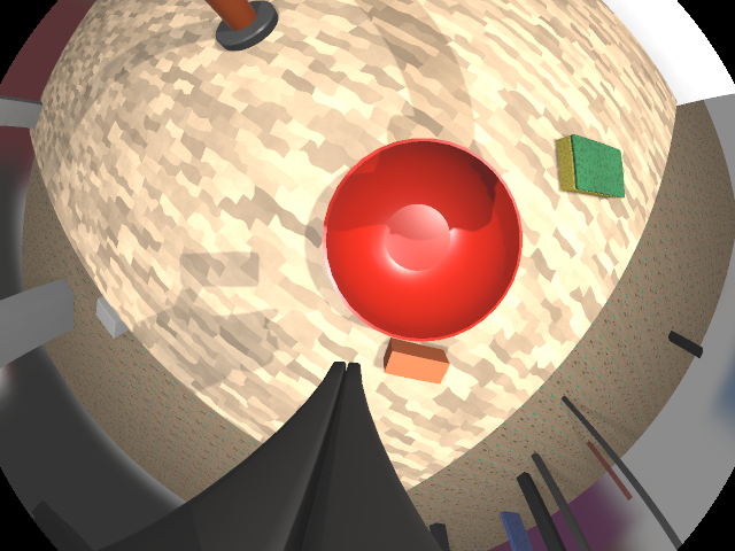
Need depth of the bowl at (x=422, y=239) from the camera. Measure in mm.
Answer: 269 mm
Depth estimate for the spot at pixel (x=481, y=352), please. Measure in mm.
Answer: 301 mm
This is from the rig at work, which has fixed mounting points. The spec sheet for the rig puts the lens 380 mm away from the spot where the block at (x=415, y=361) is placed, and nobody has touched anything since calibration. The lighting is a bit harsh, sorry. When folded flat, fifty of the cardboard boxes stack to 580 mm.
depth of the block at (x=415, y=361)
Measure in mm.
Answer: 380 mm
